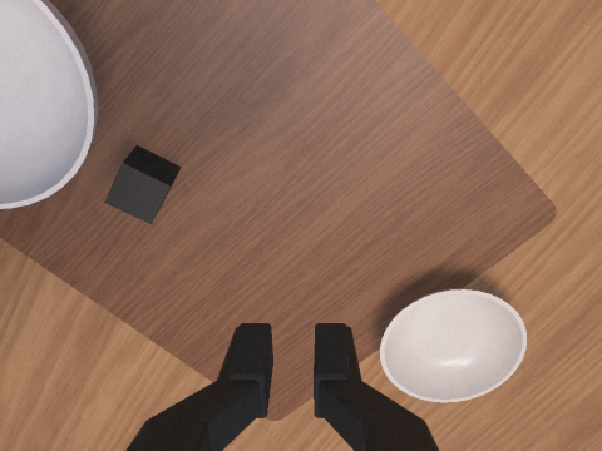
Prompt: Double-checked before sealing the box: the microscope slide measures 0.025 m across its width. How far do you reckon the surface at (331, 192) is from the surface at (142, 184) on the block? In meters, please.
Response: 0.113 m

